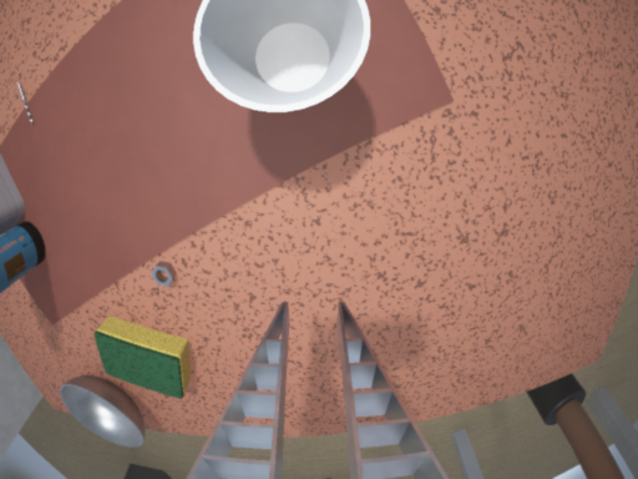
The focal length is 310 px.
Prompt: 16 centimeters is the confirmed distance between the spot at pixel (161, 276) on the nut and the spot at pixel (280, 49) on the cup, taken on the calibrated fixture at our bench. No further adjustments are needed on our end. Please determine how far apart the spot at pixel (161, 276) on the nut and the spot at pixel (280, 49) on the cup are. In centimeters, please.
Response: 16 centimetres

